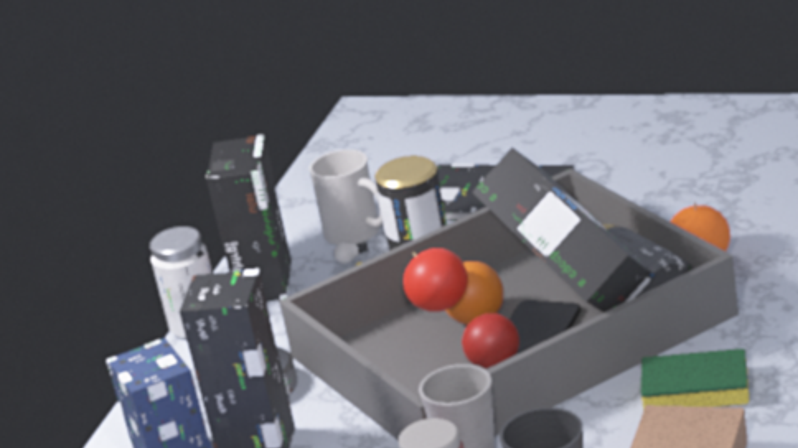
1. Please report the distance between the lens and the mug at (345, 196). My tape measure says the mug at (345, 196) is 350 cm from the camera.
350 cm
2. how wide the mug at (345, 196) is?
9 cm
